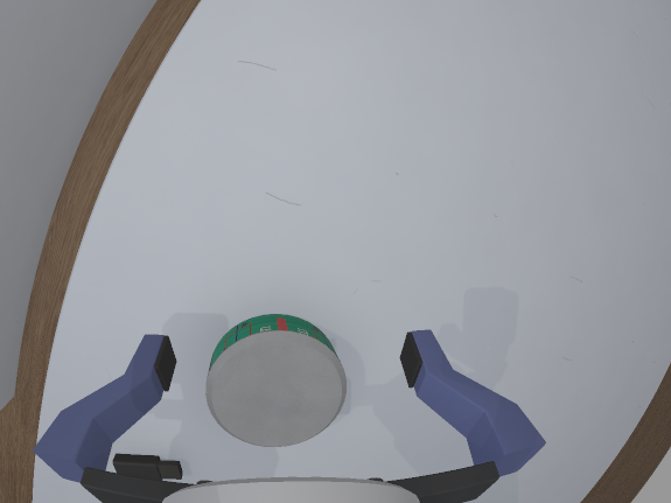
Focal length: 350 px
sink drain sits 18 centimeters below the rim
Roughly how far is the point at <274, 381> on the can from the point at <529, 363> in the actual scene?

Close to 23.5 centimeters.

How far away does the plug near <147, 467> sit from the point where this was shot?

Its depth is about 20.4 centimeters.

